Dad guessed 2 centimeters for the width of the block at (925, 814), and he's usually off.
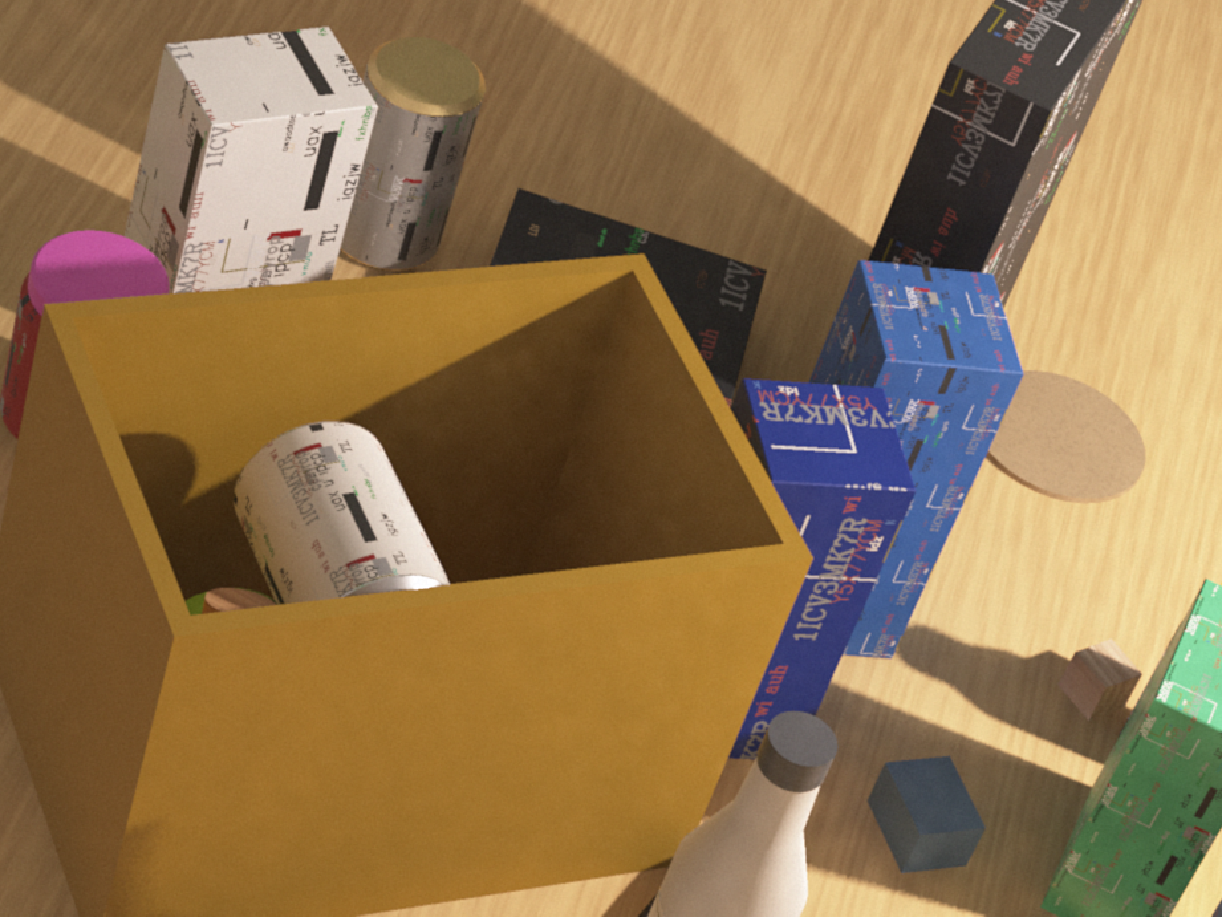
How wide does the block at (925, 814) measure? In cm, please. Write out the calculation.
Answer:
Distance ≈ 172.2 cm
Edges: (884, 834), (968, 792)
Apparent span = √((968 − 884)² + (834 − 792)²) = 94 px
Focal length ≈ 3490 px
Real span = distance × apparent span ÷ focal length = 172.2 × 94 ÷ 3490 = 4.6 cm
